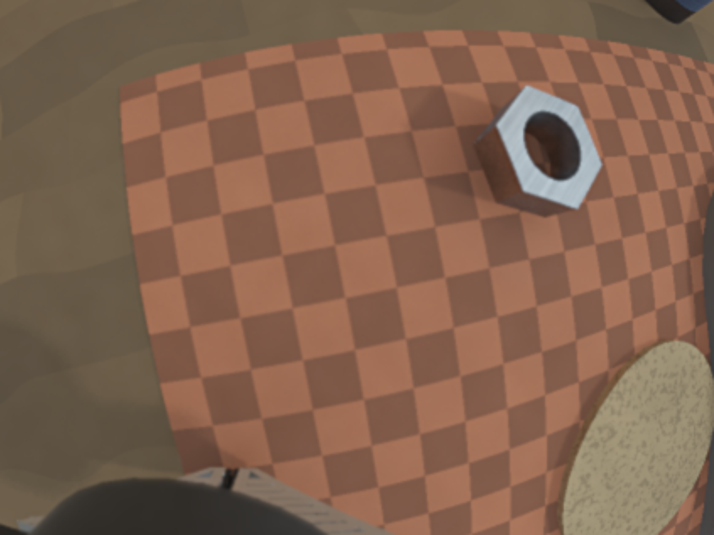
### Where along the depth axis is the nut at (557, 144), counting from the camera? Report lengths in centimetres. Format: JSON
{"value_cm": 11.1}

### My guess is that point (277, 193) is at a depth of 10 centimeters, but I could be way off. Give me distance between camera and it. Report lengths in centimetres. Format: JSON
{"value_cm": 10.6}

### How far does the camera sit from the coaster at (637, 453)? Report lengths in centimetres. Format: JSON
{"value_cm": 11.5}

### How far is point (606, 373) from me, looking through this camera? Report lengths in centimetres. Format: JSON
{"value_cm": 11.8}

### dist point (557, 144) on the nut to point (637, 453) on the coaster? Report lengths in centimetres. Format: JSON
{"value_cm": 11.6}

